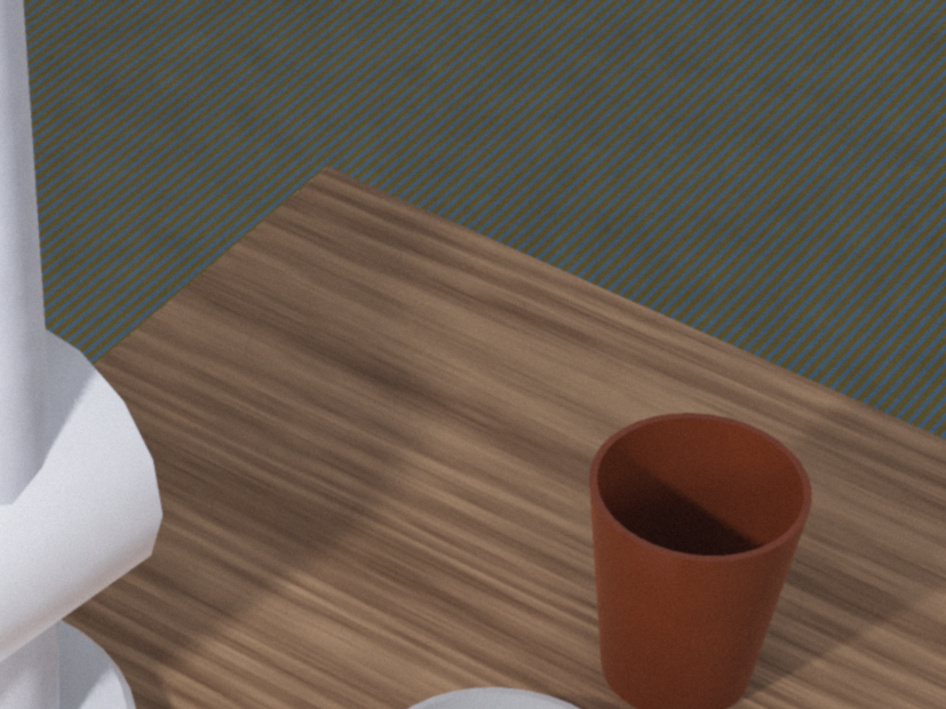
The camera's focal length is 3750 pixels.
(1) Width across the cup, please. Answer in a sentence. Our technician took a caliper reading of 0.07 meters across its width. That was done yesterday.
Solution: Width-wise, the cup comes in at 0.07 meters.
